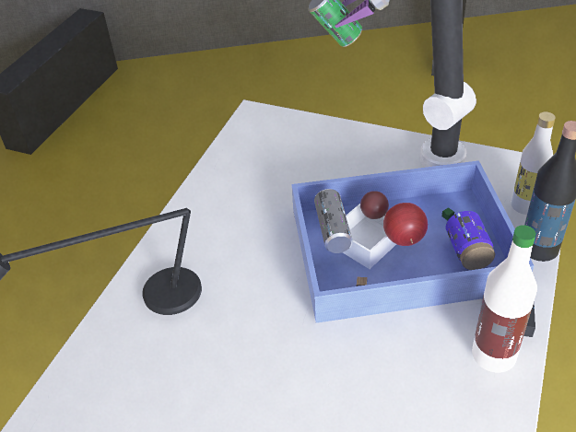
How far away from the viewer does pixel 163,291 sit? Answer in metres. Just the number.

1.33

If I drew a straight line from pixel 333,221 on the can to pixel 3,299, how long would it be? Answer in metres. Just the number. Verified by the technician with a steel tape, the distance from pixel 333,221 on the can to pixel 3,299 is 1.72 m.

1.72

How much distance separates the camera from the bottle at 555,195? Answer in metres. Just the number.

1.23

